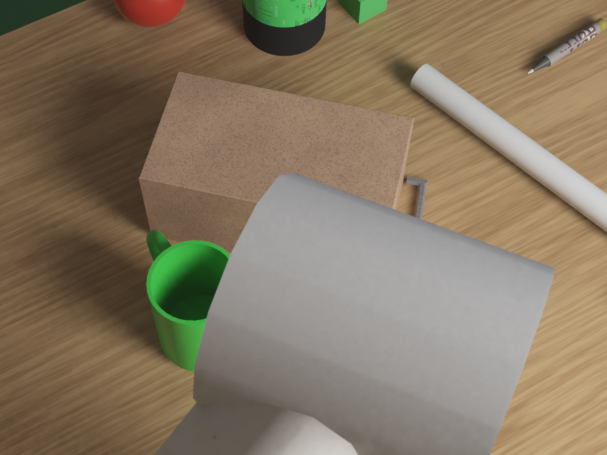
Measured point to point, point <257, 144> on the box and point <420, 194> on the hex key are 16 cm apart.
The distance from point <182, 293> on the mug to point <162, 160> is 11 cm.
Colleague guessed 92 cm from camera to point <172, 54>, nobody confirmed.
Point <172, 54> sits 98 cm from the camera.
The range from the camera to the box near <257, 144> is 82 cm.
